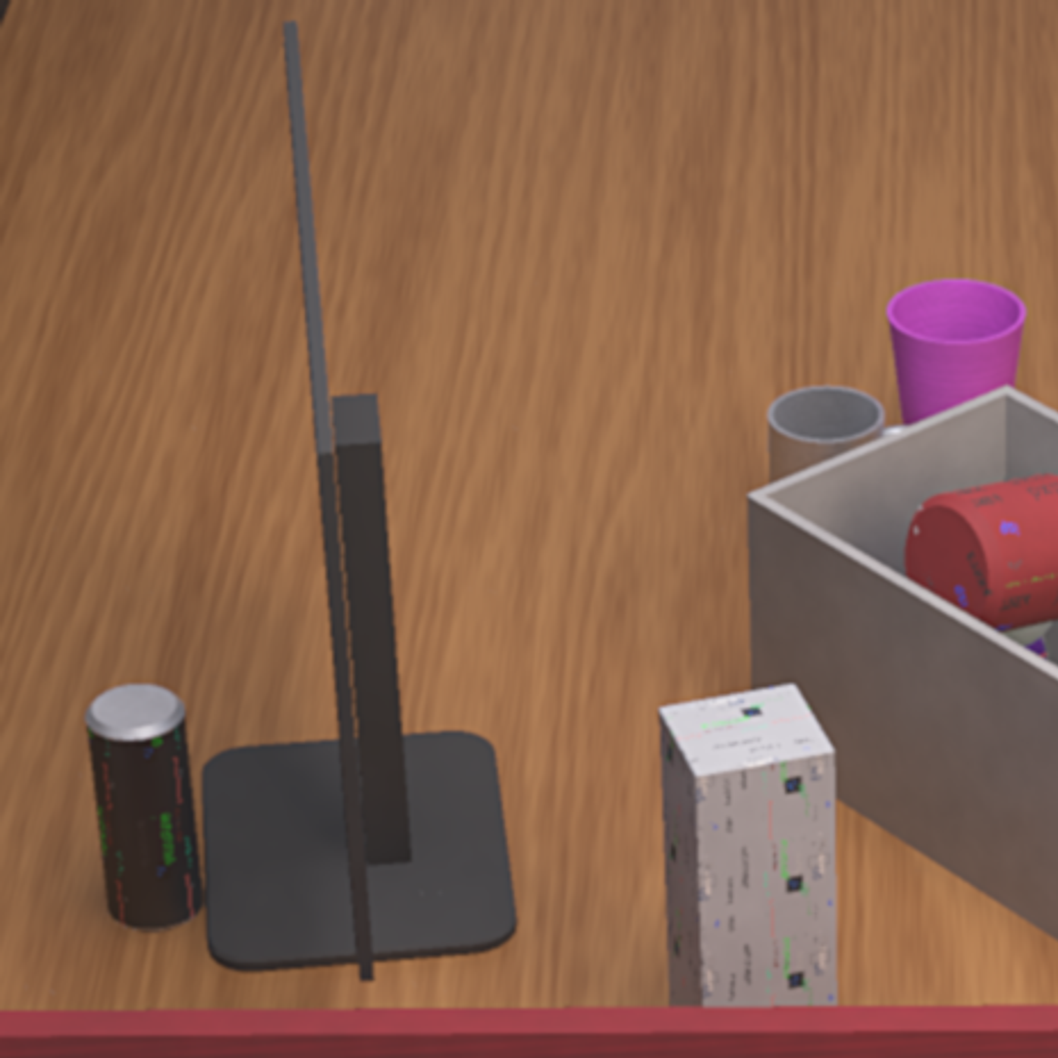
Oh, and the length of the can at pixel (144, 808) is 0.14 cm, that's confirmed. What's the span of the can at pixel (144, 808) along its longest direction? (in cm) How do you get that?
0.14 cm can't be right, so I'll go by the picture.
Depth ≈ 255.0 cm
Opposite edges: (132, 685), (159, 931)
Span in pixels = sqrt((159 - 132)^2 + (931 - 685)^2) = 247 px
Focal length ≈ 4660 px
True span = depth * span in pixels / focal length = 255.0 * 247 / 4660 = 13.5 cm
